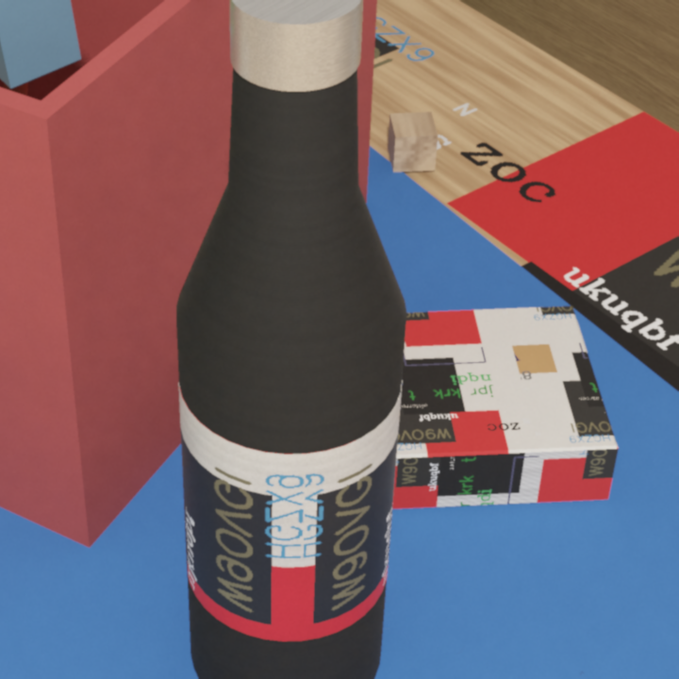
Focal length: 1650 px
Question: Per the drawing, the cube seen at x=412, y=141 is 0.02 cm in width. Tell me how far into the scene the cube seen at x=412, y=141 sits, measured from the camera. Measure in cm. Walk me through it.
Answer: 0.02 cm can't be right, so I'll go by the picture.
True size ≈ 2.1 cm
Opposite edges: (388, 142), (437, 142)
Size in pixels = 437 − 388 = 49 px
Distance = focal length × true size ÷ size in pixels = 1650 × 2.1 ÷ 49 = 70.7 cm
